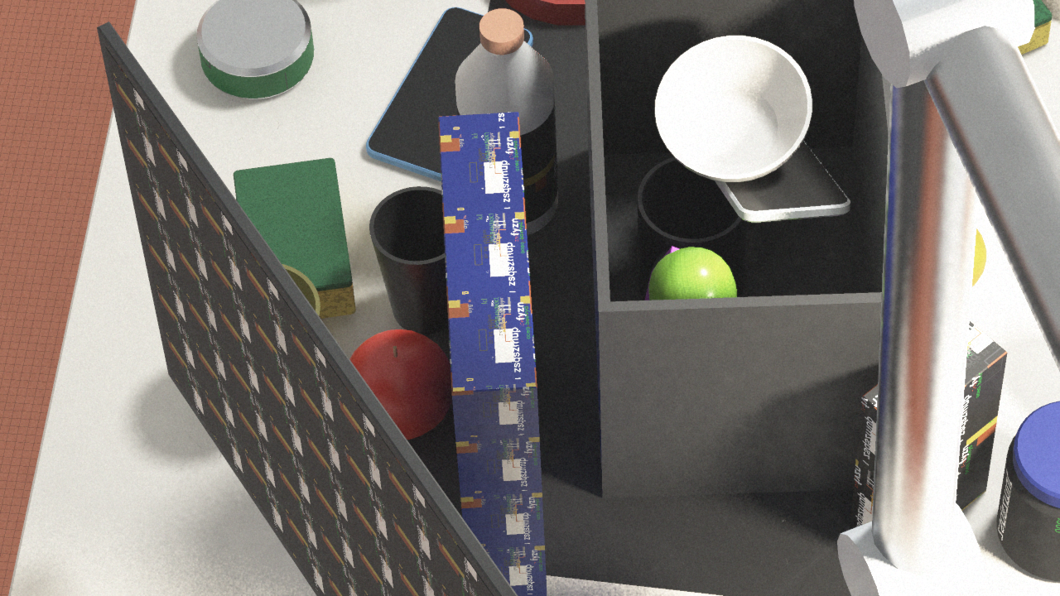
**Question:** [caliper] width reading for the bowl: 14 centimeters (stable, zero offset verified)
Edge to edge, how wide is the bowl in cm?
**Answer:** 14

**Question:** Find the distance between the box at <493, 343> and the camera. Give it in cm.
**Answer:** 272

